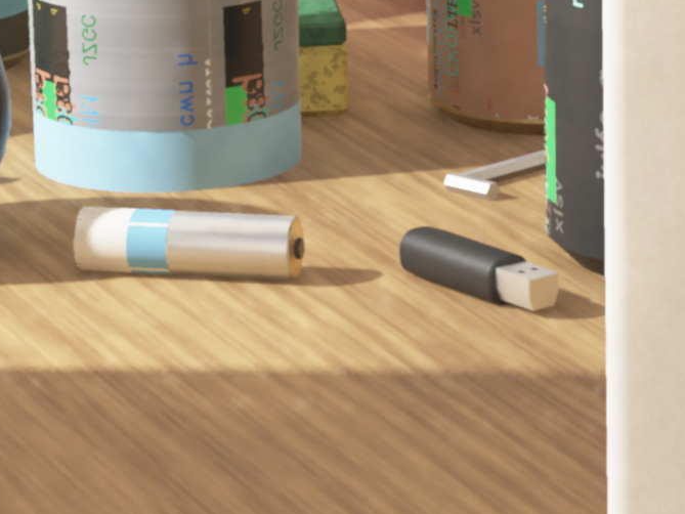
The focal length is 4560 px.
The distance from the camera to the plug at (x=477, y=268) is 989 millimeters.
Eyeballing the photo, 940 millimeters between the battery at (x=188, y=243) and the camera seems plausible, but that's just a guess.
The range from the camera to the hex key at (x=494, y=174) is 1089 millimeters.
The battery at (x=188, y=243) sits 1012 millimeters from the camera.
